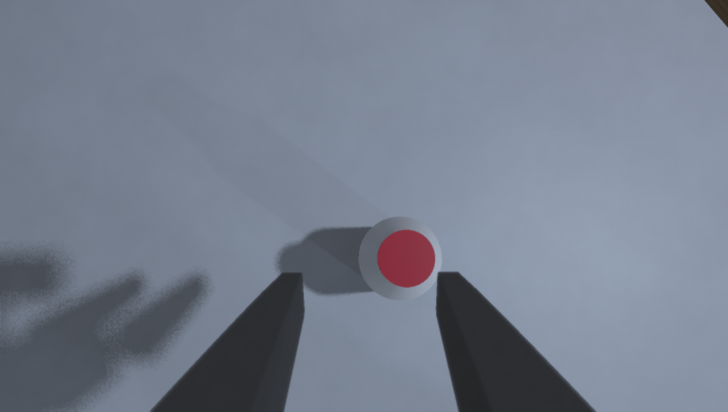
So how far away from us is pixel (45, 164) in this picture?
approx. 372 mm
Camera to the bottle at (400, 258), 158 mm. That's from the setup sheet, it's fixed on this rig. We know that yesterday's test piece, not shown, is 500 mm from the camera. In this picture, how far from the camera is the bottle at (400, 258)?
158 mm
